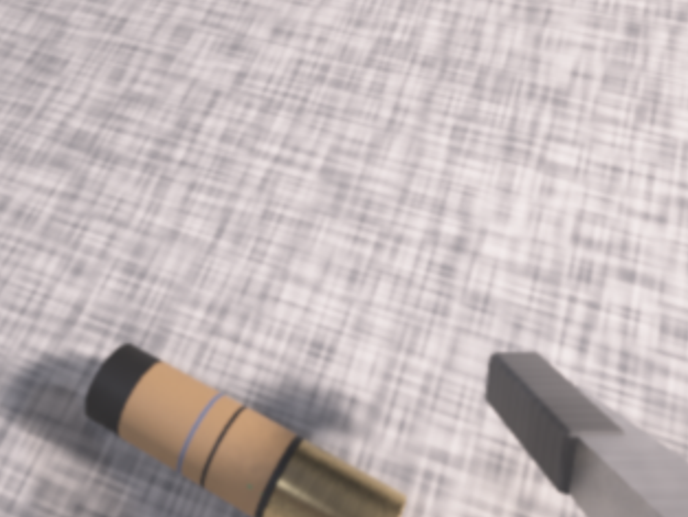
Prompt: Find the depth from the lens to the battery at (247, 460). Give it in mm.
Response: roughly 132 mm

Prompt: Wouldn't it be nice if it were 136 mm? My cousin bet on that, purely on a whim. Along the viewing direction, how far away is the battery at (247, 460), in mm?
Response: roughly 132 mm

